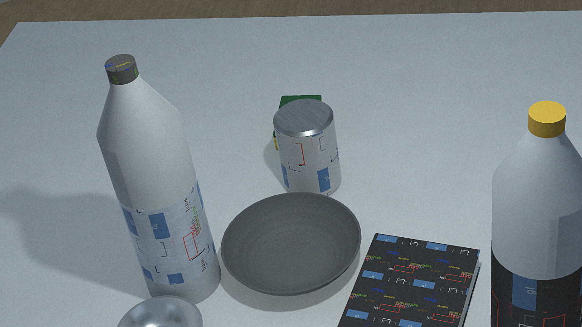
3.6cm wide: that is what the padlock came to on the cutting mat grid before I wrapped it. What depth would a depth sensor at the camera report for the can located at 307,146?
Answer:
113.8cm
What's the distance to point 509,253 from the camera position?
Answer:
84.9cm
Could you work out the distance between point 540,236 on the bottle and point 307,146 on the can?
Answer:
38.6cm
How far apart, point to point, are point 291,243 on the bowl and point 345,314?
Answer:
15.3cm
